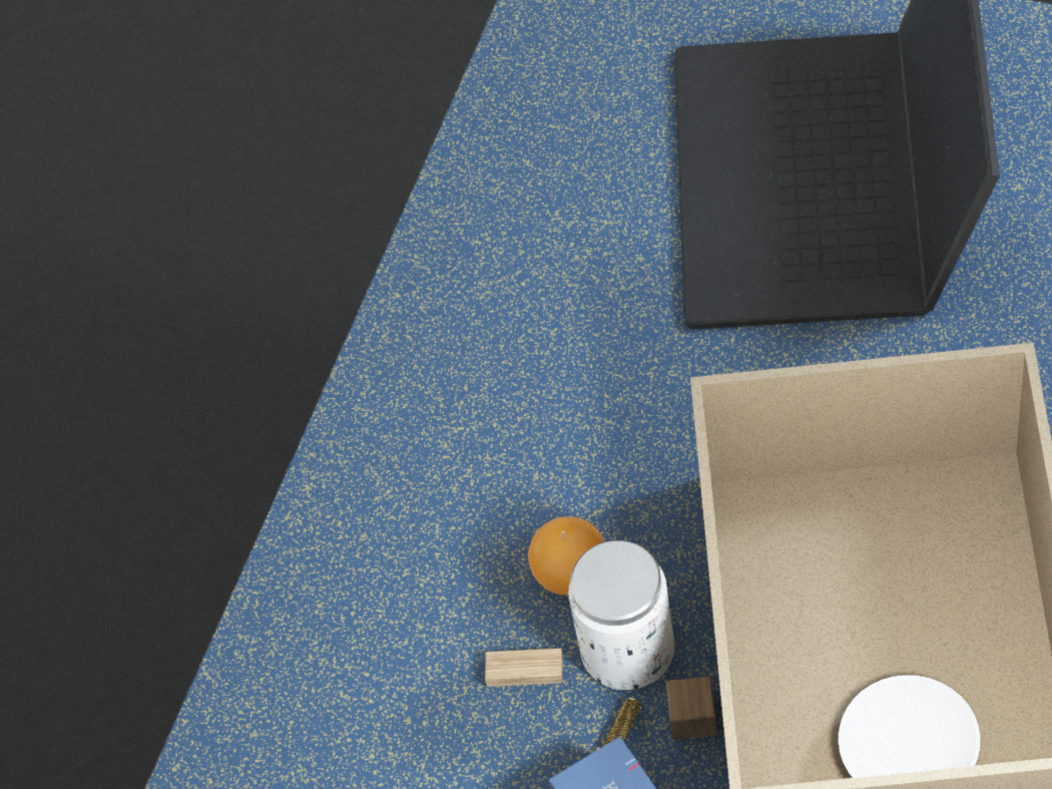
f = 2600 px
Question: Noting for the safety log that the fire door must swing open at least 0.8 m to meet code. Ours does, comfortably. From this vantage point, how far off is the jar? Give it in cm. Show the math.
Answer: True span ≈ 8.1 cm
Edges: (574, 621), (668, 608)
Span in pixels = √((668 - 574)² + (621 - 608)²) = 95 px
Distance = focal length × true span / span in pixels = 2600 × 8.1 / 95 = 221.7 cm
